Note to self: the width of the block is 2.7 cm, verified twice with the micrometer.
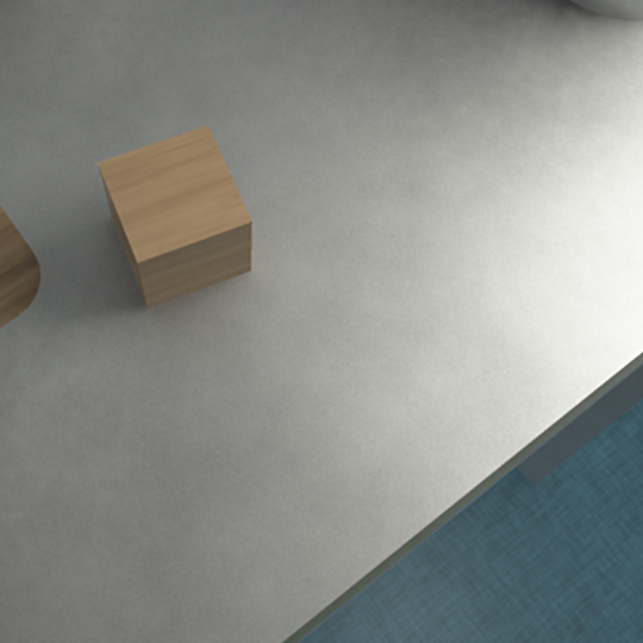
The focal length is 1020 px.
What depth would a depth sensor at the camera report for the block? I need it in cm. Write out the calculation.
True size ≈ 2.7 cm, as given
Edge pixels: (120, 236), (238, 193)
Apparent size = √((238 − 120)² + (236 − 193)²) = 126 px
Depth = focal length × true size ÷ apparent size = 1020 × 2.7 ÷ 126 = 21.9 cm
